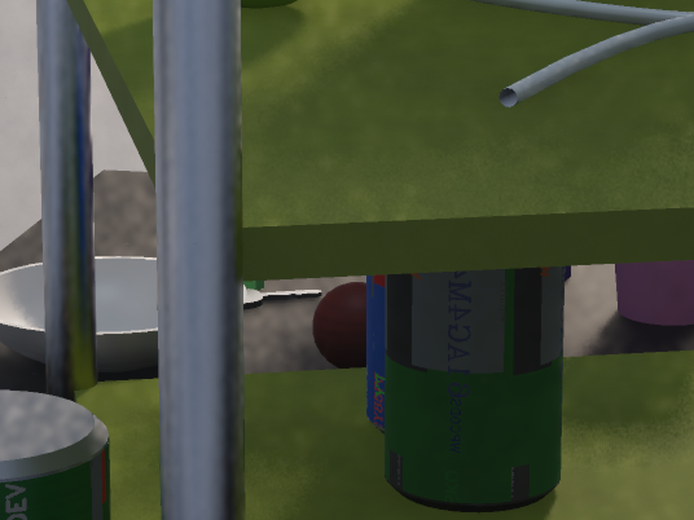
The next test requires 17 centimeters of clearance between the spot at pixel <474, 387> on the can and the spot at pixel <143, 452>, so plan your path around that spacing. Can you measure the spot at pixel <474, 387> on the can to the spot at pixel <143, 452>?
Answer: around 15 centimeters
